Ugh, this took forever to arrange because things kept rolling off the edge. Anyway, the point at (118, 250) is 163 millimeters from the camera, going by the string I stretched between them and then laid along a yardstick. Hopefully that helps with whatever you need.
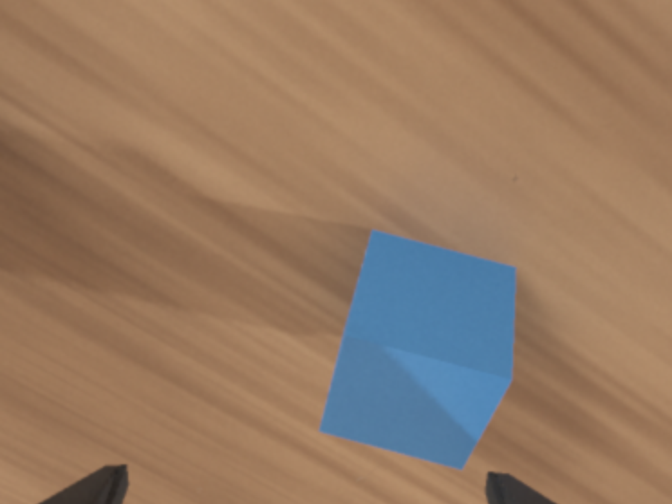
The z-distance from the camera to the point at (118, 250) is 163 millimeters.
